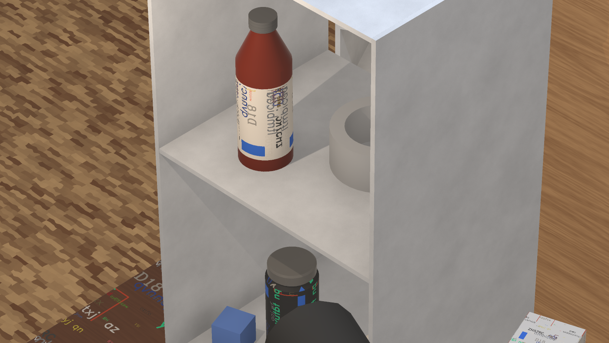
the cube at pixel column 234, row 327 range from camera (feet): 9.8
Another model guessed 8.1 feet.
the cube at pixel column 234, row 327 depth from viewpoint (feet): 9.8
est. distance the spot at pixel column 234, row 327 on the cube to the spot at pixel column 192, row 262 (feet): 0.3
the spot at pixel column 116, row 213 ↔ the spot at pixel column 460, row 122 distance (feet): 5.7
